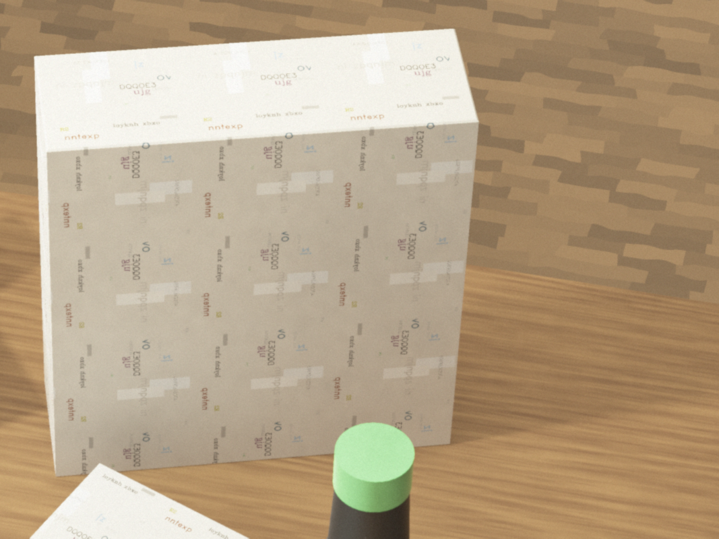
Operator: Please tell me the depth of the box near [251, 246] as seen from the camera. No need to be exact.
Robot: 1.5m.
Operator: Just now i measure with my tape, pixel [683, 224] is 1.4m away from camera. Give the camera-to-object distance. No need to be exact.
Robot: 1.4m.
